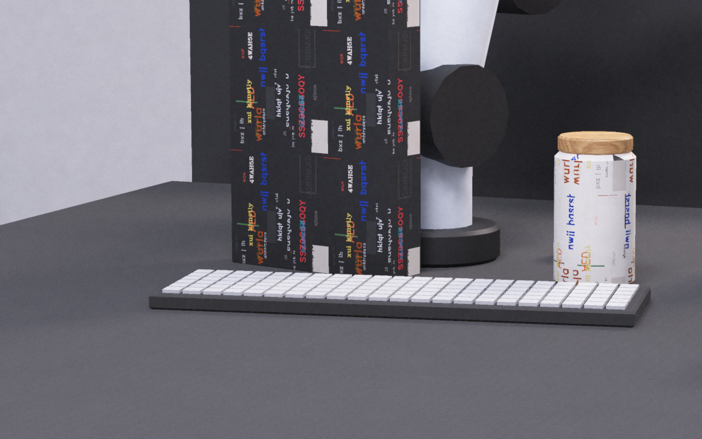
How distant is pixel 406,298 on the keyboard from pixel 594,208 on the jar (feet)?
0.7 feet

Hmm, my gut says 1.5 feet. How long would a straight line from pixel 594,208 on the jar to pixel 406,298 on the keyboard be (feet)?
0.7 feet

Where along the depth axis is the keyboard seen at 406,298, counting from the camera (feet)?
6.8 feet

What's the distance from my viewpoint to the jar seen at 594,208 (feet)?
7.1 feet

